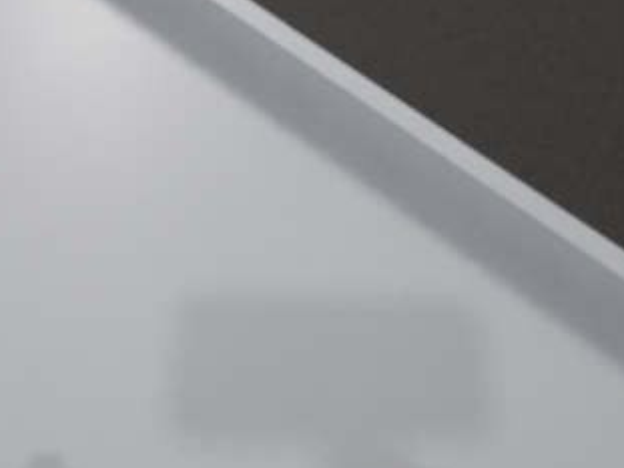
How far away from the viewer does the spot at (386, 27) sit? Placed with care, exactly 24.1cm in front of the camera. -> 24.1cm.
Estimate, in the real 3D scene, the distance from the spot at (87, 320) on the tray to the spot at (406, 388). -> 6.7cm.
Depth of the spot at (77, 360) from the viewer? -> 15.3cm.
